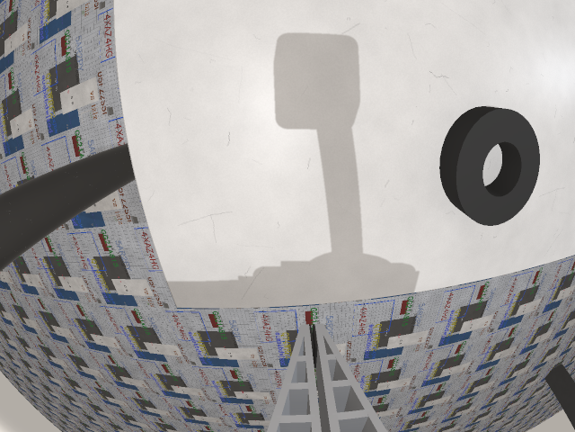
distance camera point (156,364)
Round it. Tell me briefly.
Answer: I'd estimate 116 cm.
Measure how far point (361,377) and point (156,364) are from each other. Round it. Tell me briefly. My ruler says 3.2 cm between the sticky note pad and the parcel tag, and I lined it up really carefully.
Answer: roughly 103 cm
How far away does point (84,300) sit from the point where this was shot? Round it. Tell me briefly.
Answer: I'd estimate 101 cm.
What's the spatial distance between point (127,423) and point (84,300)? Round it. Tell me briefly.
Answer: That's roughly 157 cm.
